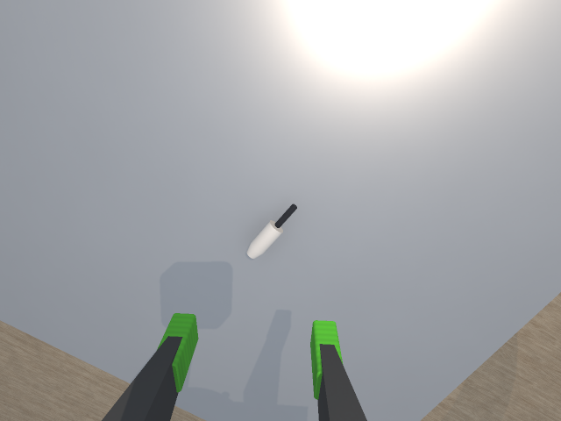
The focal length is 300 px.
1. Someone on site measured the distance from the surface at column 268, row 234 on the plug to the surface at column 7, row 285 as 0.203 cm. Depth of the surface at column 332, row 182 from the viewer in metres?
Roughly 0.183 meters
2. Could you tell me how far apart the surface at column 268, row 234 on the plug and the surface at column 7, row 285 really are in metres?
That 0.203 cm doesn't fit this picture. I'd estimate 0.203 meters.
